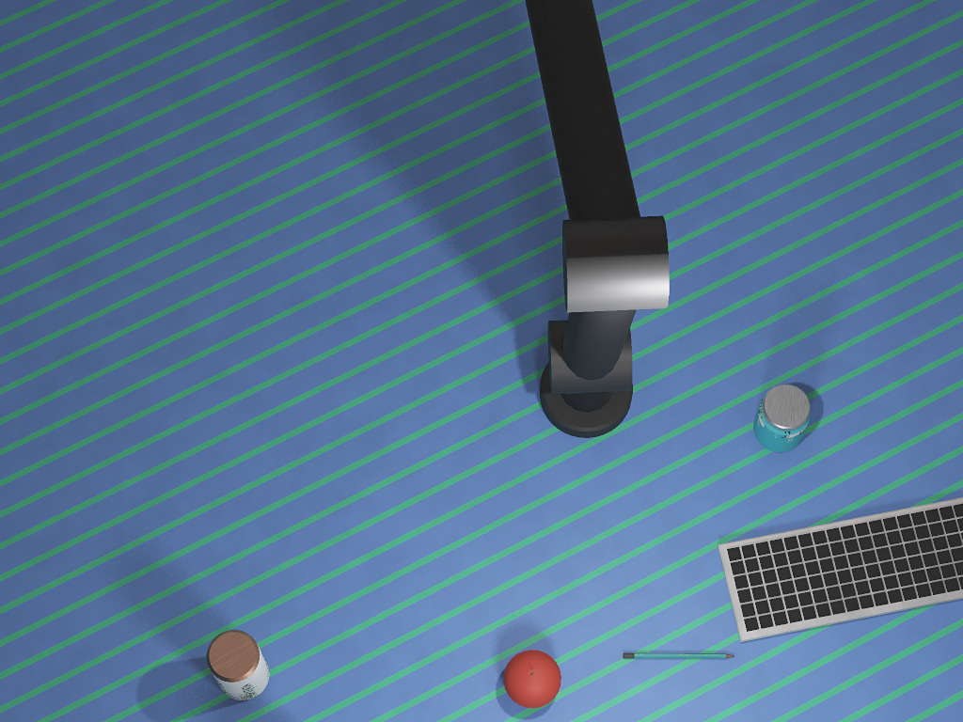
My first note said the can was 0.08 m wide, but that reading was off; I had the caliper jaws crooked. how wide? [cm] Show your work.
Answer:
Distance from the camera: about 266.3 cm
Edge pixels: (214, 676), (261, 653)
Size in the image = sqrt((261 - 214)^2 + (676 - 653)^2) = 52 px
Focal length: about 2160 px
Actual size = distance from the camera * size in the image / focal length = 266.3 * 52 / 2160 = 6.4 cm
